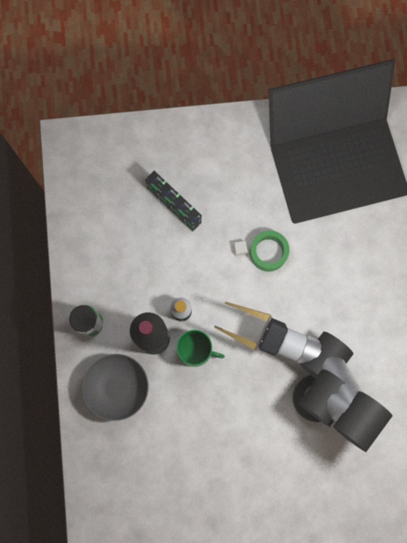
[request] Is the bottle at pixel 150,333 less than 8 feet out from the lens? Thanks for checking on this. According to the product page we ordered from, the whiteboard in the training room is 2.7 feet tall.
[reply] Yes.
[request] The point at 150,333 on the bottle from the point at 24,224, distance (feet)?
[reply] 3 feet.
